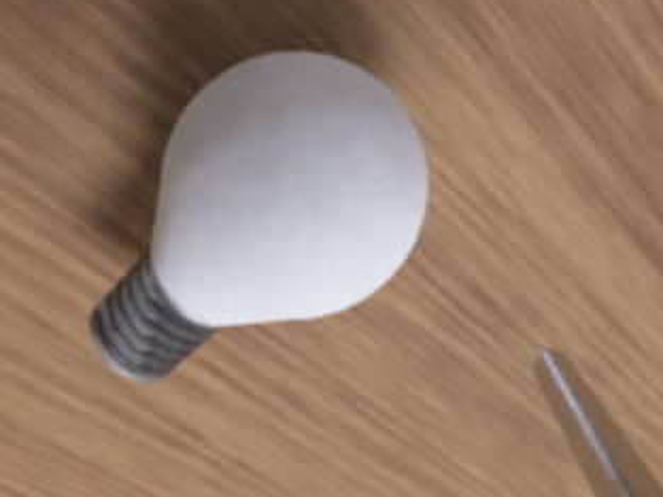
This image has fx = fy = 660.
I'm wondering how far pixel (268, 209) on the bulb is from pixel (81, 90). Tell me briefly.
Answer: The distance is about 68 mm.
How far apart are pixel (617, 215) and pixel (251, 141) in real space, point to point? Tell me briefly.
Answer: Roughly 119 mm.
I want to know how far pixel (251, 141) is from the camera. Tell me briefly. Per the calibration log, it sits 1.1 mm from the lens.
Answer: That 1.1 mm doesn't fit this picture. I'd estimate 116 mm.
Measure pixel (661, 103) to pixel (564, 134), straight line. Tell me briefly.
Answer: Looks like 23 mm.
